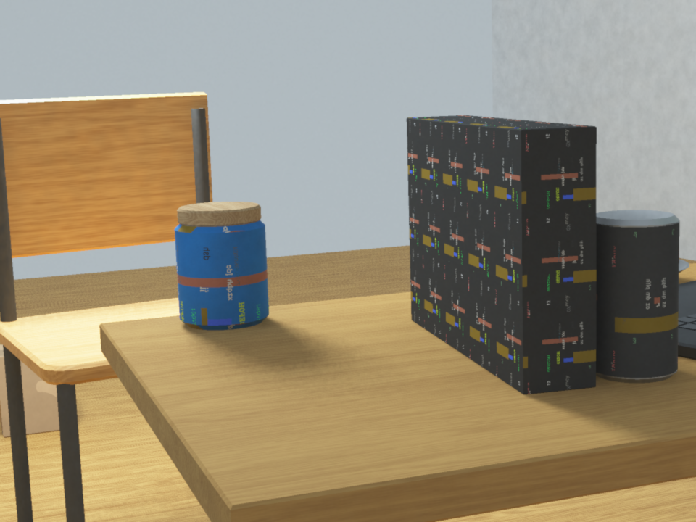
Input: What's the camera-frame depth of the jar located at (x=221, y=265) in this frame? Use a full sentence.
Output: Measured from the camera, the jar located at (x=221, y=265) is 107.2cm away.
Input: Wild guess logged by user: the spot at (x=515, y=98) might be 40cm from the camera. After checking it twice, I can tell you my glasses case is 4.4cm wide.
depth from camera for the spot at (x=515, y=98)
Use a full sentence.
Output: The camera depth at the spot at (x=515, y=98) is 619.4cm.
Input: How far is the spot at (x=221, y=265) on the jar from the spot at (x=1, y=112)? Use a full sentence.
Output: The spot at (x=221, y=265) on the jar and the spot at (x=1, y=112) are 111cm apart.
